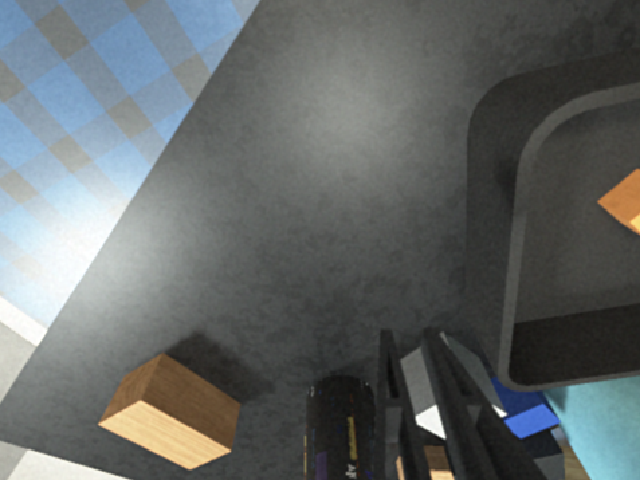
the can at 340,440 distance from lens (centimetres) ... 21
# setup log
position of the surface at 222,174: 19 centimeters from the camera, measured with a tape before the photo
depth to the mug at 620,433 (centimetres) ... 23
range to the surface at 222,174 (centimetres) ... 19
